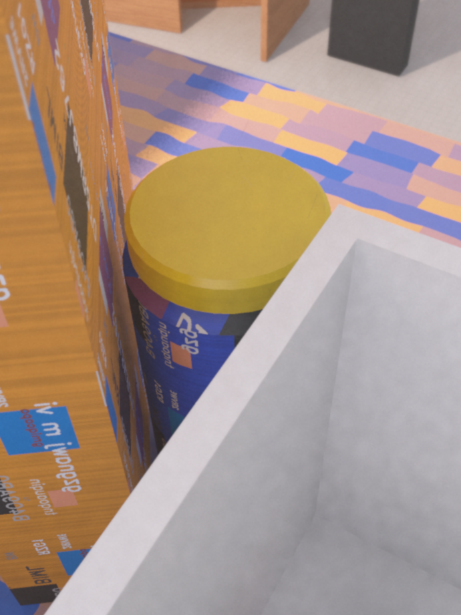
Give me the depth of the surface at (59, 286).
16.6 cm
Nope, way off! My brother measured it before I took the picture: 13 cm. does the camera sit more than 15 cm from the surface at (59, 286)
No
